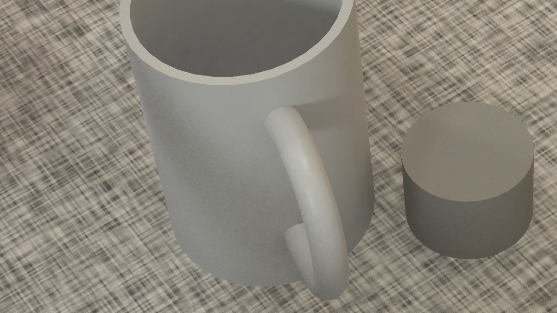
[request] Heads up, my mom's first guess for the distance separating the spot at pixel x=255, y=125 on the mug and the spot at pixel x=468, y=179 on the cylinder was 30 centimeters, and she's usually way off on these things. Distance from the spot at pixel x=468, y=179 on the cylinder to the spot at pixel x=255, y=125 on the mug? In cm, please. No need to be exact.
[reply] 7
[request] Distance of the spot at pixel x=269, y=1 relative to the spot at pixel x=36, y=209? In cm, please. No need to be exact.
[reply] 11
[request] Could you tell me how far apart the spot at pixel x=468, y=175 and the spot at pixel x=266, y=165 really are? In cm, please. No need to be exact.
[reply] 6
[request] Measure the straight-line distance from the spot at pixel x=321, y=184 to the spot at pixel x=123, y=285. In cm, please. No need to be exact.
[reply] 10
